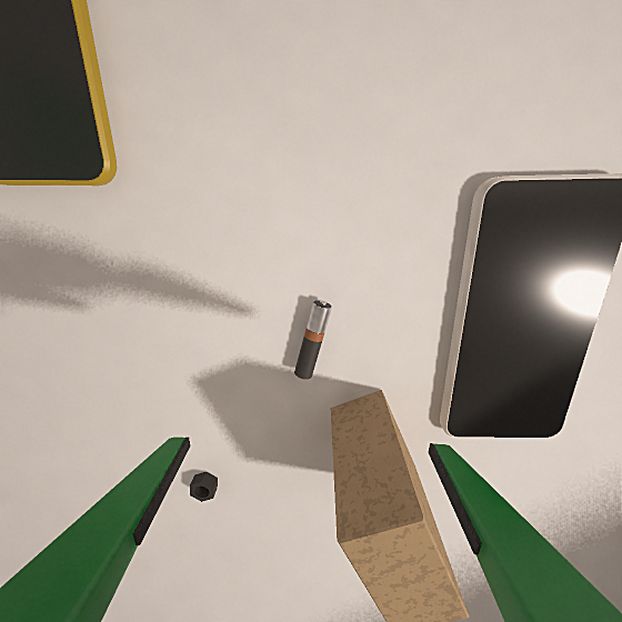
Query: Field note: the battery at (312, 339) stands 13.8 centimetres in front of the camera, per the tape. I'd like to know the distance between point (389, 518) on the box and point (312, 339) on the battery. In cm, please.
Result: Approx. 7.2 centimetres
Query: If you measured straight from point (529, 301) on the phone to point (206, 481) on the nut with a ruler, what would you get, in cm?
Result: Approx. 19 centimetres
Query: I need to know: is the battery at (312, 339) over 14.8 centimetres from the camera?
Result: No
